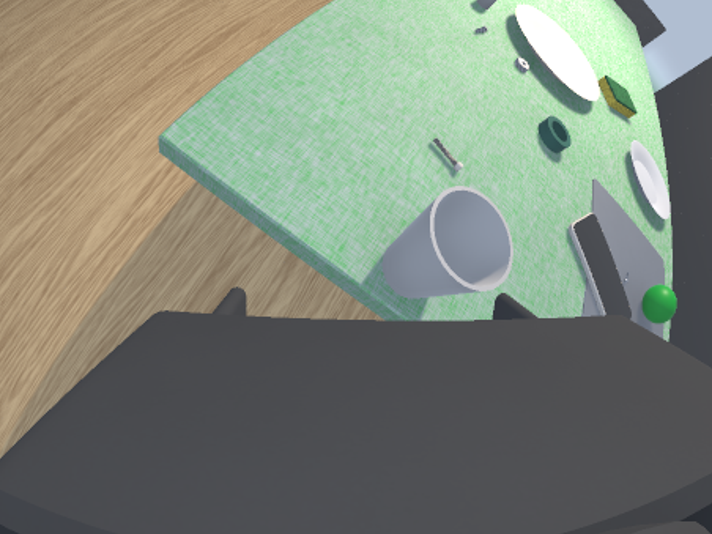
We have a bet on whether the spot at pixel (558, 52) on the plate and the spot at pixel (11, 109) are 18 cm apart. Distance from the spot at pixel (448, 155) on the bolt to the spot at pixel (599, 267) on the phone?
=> Straight line: 24.8 cm.
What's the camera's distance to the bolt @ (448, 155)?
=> The bolt @ (448, 155) sits about 35.9 cm away.
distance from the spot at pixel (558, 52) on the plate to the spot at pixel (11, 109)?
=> Close to 169 cm.
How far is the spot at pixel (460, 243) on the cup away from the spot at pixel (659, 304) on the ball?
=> roughly 37.3 cm
